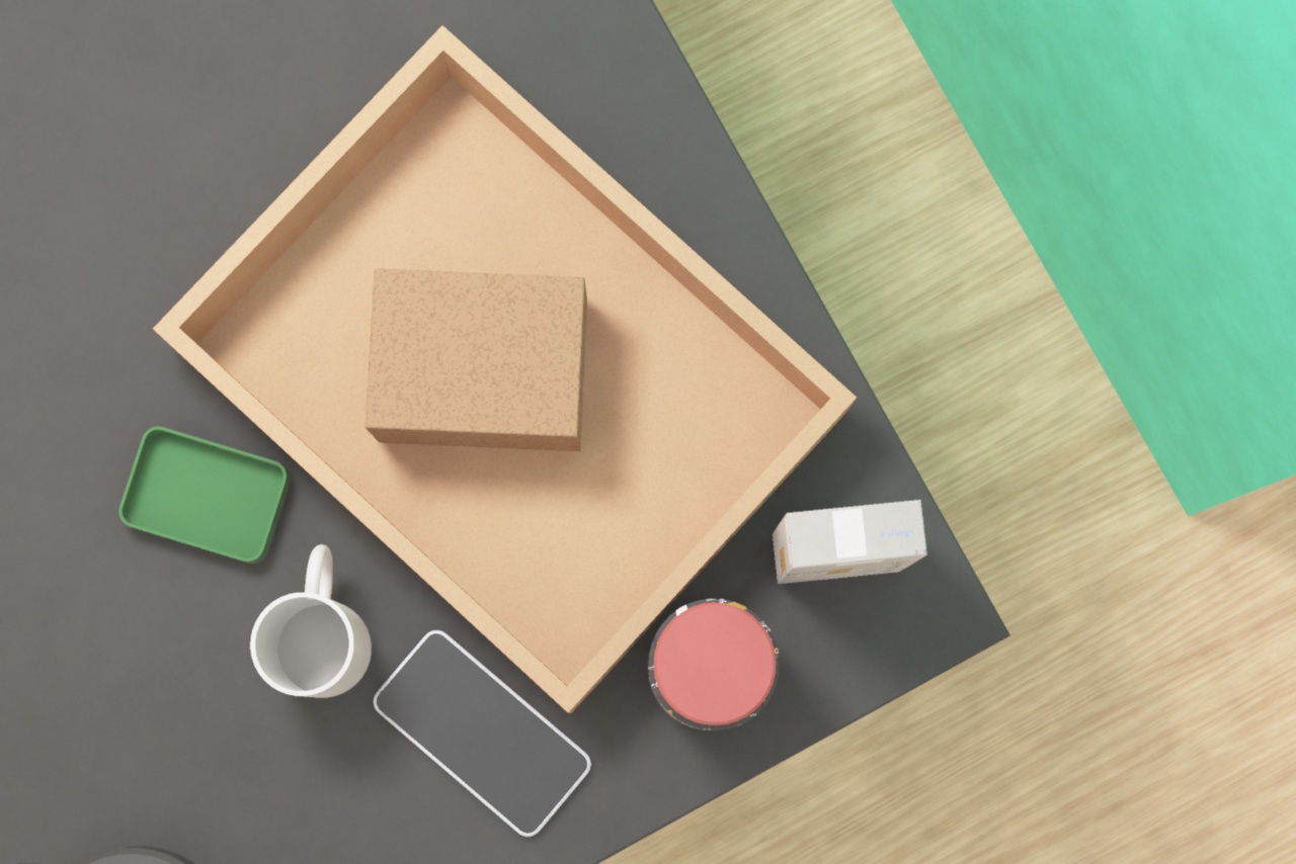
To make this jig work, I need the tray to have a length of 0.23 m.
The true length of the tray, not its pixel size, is 0.11 m.
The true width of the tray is 0.08 m.
